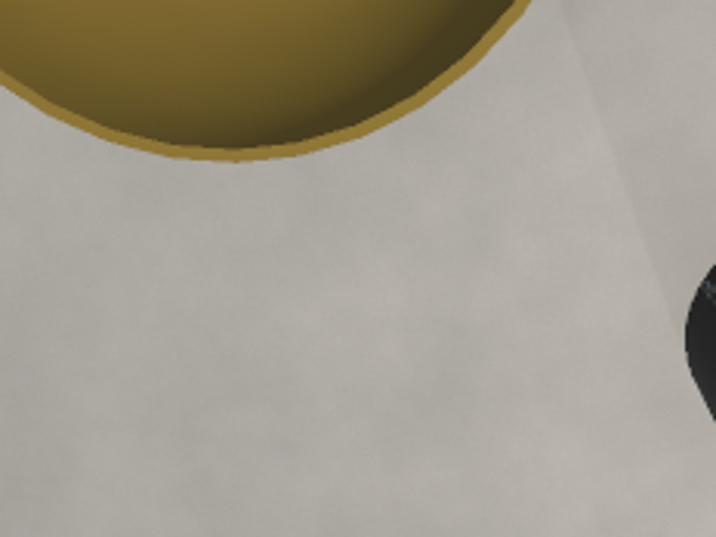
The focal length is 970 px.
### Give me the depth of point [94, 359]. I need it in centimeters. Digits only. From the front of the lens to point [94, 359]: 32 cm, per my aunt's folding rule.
32

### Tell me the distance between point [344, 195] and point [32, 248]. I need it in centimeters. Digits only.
10

